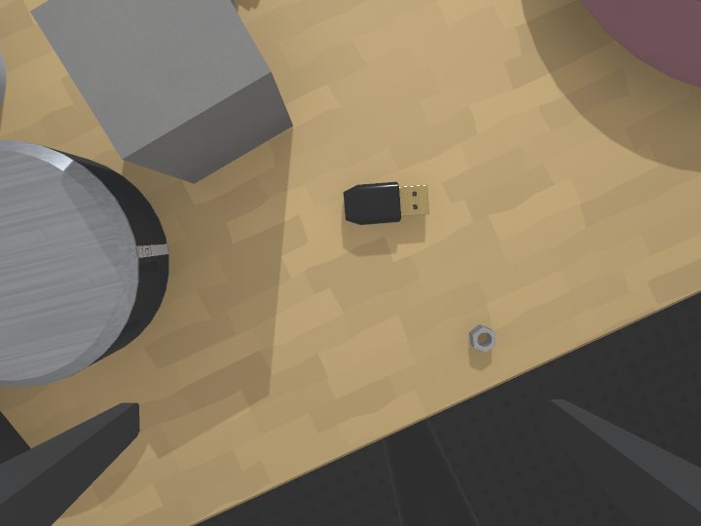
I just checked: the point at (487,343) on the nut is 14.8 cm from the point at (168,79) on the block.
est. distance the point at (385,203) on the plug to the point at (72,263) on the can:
11 cm
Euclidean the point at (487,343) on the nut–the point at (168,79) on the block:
14.8 cm
